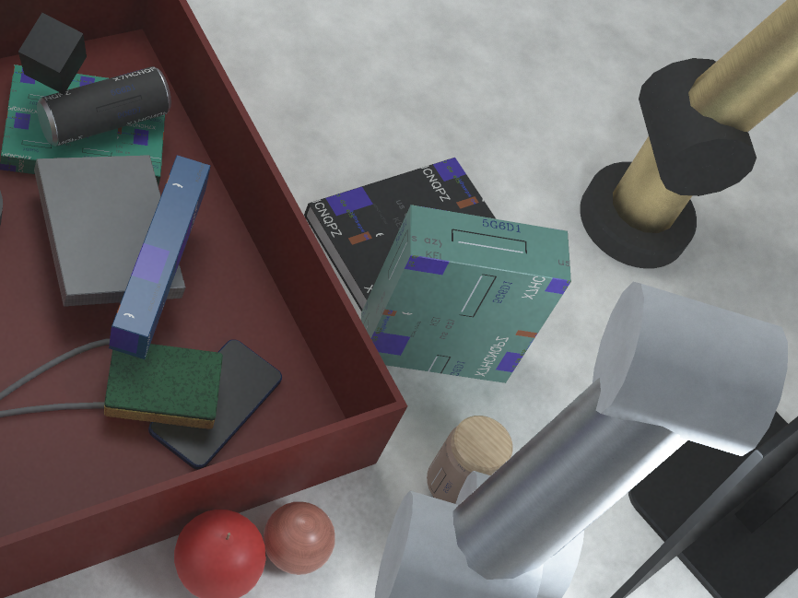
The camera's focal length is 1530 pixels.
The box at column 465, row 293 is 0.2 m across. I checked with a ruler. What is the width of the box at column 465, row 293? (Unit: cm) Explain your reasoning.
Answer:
True size = 20.0 cm (from the question)
No estimate is needed, so the answer is 20.0 cm.
